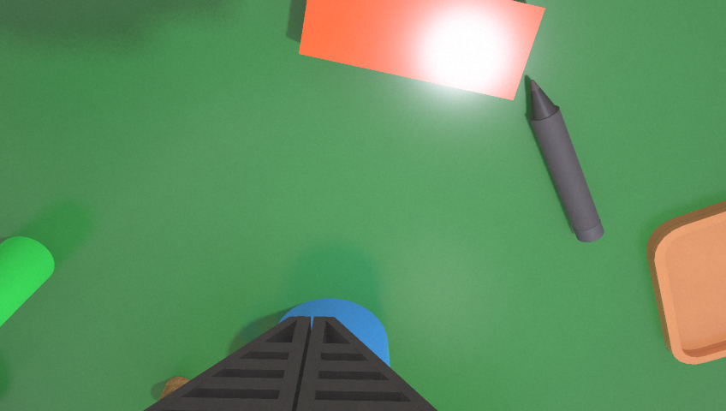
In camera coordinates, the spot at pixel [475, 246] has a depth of 35.1 centimeters.
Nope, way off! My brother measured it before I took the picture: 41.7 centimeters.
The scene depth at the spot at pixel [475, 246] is 41.7 centimeters.
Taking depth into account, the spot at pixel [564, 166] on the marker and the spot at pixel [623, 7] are 11.3 centimeters apart.
